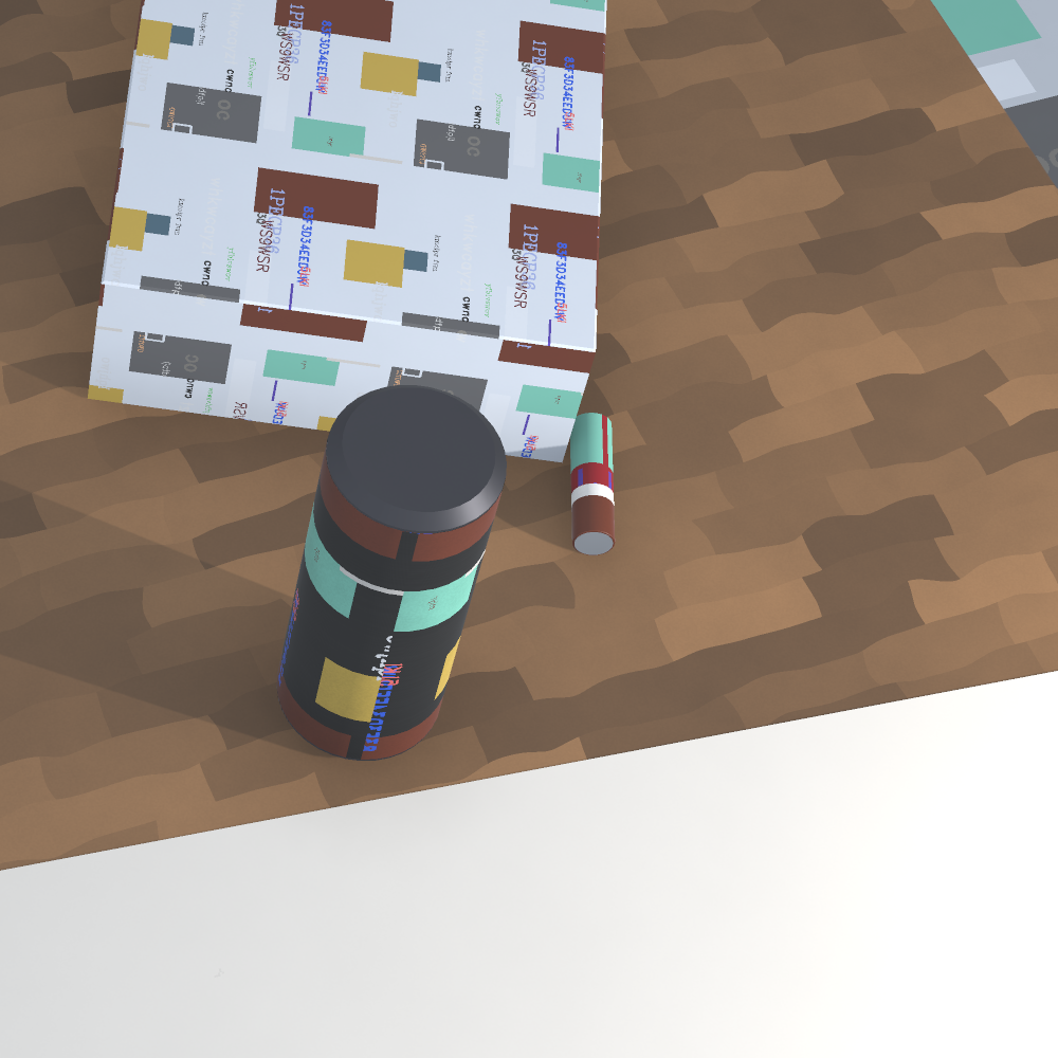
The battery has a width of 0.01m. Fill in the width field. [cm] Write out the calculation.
Physical span ~ 1.0 cm (as stated)
So the width is 1.0 cm.
